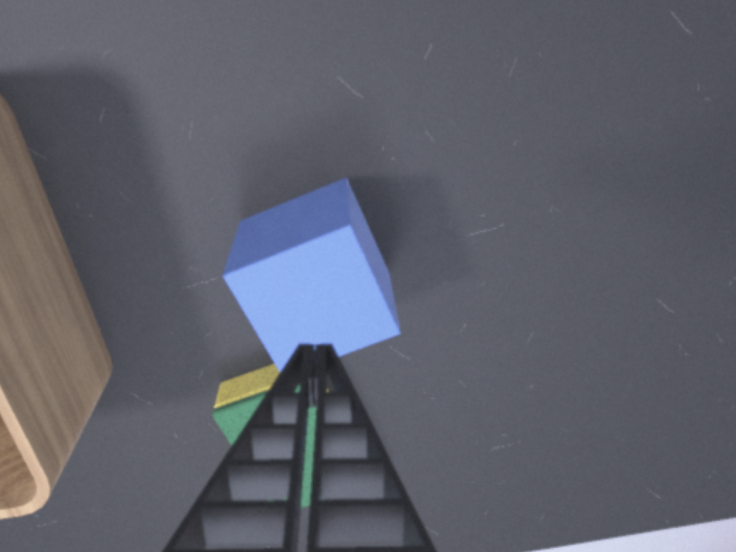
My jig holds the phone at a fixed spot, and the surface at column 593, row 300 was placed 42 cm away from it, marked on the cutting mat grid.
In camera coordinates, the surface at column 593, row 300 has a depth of 42 cm.
